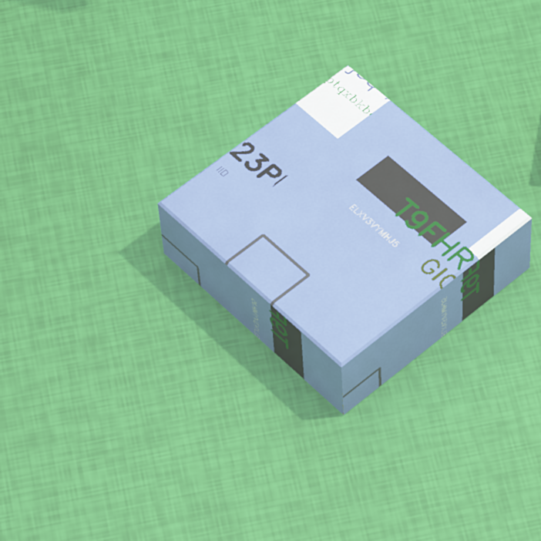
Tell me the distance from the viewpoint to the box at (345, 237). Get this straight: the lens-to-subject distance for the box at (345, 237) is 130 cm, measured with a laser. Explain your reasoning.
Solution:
Distance: about 130.0 cm (from the question)
So the depth is 130.0 cm.
